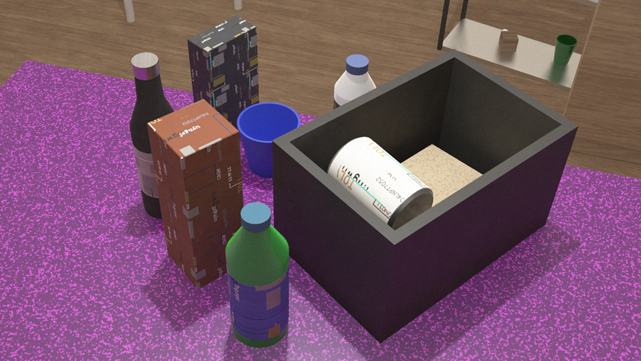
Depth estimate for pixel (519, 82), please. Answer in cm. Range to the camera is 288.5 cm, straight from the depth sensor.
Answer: 288.5
